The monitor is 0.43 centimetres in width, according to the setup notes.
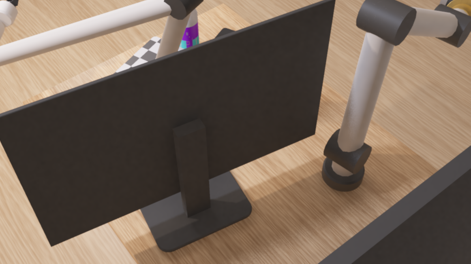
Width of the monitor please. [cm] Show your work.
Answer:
0.43 centimetres can't be right, so I'll go by the picture.
Depth ≈ 110.9 cm
Edges: (29, 202), (319, 100)
Apparent size = sqrt((319 - 29)^2 + (202 - 100)^2) = 307 px
Focal length ≈ 570 px
Actual size = depth * apparent size / focal length = 110.9 * 307 / 570 = 59.7 cm
